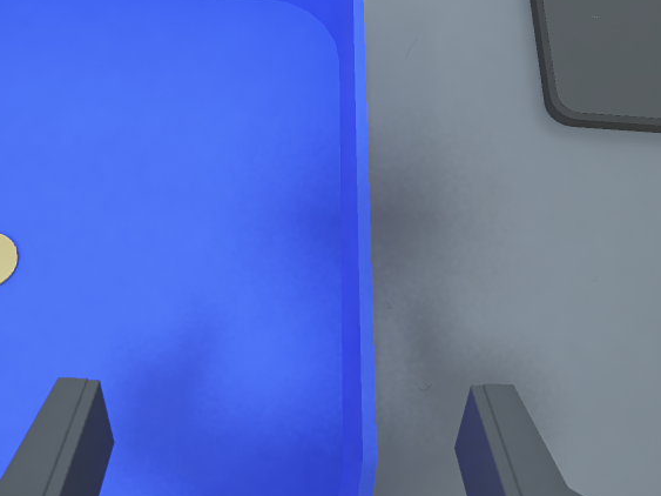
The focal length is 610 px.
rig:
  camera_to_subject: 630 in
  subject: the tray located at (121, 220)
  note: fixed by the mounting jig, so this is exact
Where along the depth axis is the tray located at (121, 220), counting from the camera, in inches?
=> It looks closer to 8.1 in, so I'd double-check that 630 in.
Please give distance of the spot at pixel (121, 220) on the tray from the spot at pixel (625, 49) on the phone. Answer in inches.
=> roughly 8.3 in
